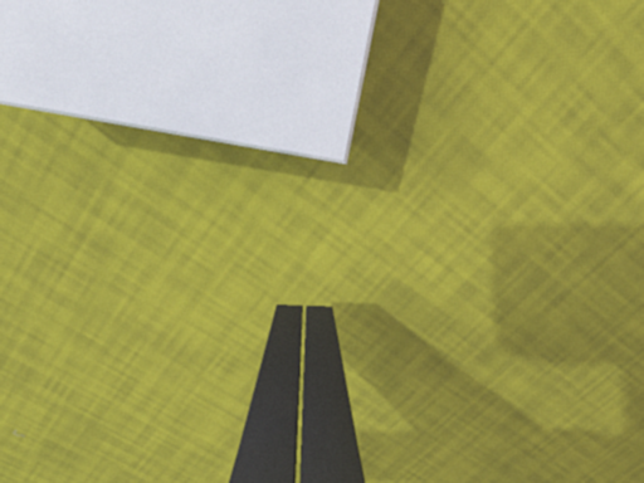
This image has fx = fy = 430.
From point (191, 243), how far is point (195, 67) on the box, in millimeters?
55
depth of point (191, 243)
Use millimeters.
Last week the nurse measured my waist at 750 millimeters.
122
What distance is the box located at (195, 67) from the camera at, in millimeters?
80
